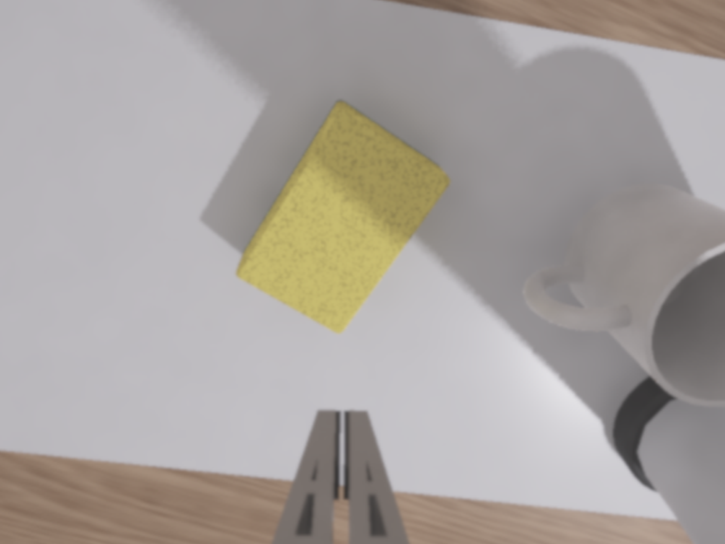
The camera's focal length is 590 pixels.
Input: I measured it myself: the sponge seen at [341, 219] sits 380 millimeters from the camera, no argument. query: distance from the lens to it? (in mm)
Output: 380 millimeters
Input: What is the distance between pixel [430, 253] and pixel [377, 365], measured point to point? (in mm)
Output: around 102 millimeters
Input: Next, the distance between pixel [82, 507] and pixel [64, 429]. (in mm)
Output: around 83 millimeters
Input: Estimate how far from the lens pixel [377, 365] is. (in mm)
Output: around 469 millimeters
